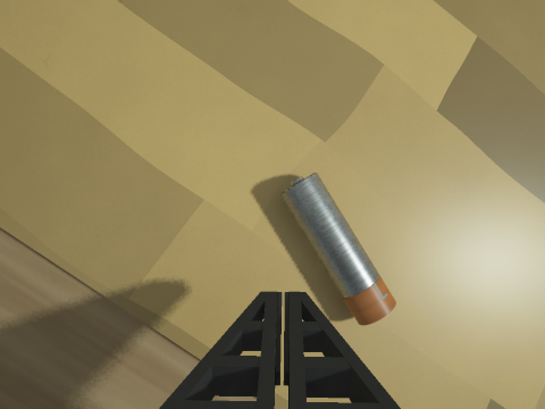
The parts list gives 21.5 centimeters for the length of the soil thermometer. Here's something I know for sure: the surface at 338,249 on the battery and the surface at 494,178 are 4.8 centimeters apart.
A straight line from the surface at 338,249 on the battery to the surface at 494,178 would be 4.8 centimeters long.
